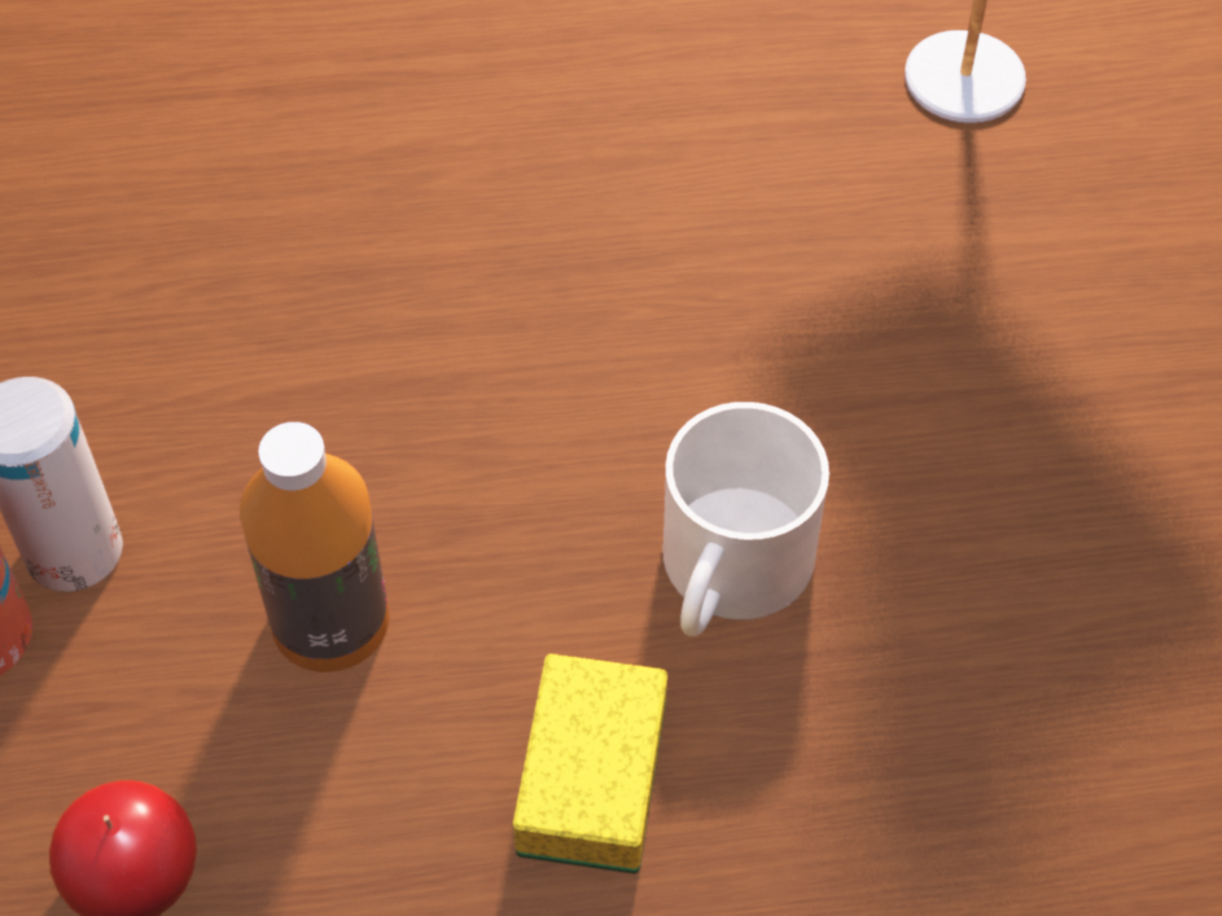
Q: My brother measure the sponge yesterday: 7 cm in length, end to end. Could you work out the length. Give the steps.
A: Physical size = 7.0 cm (as stated)
So the length is 7.0 cm.
